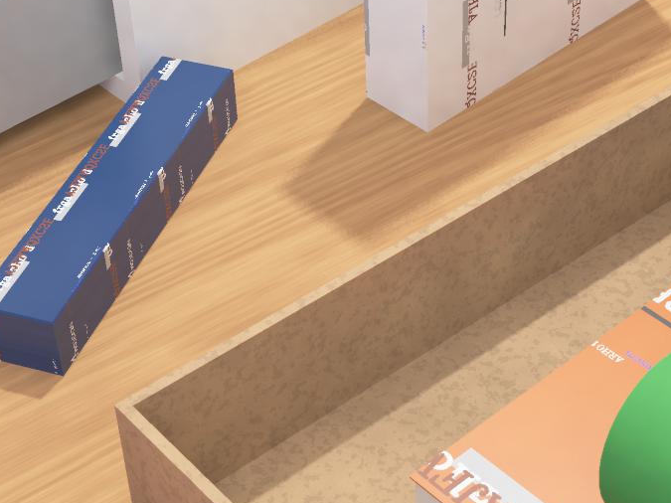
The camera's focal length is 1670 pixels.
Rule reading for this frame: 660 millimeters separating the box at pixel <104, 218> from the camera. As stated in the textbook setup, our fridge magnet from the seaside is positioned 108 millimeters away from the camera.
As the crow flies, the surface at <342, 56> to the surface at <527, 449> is 287 millimeters.
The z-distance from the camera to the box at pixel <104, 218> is 660 millimeters.
